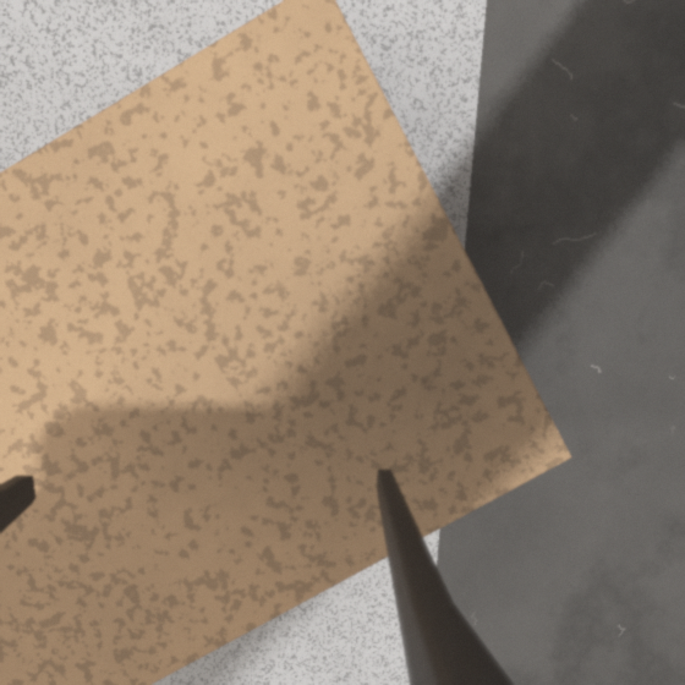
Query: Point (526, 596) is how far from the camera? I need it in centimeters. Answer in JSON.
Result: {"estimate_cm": 22}
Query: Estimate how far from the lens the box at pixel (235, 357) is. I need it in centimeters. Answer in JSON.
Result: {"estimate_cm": 14}
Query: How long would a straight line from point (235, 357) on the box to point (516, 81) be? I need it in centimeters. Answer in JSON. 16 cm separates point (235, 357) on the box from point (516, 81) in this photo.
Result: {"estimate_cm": 16}
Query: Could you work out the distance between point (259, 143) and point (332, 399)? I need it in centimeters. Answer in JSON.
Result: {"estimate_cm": 8}
